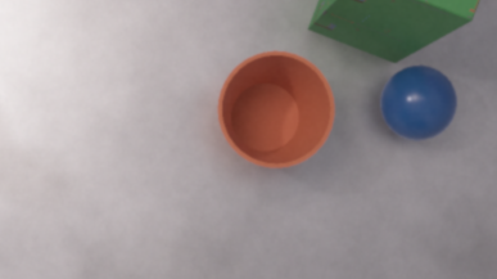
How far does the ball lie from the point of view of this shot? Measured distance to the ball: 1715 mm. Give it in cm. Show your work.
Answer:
Depth = 171.5 cm (from the question)
So the depth is 171.5 cm.
